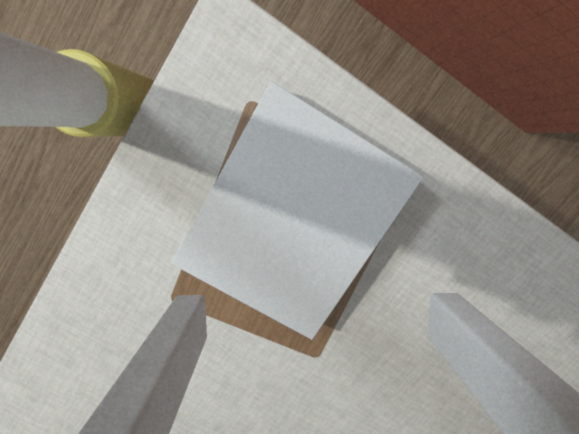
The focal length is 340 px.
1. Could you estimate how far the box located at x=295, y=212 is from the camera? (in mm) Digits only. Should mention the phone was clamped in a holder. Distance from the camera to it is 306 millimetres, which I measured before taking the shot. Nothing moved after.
306
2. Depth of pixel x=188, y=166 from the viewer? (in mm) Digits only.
340
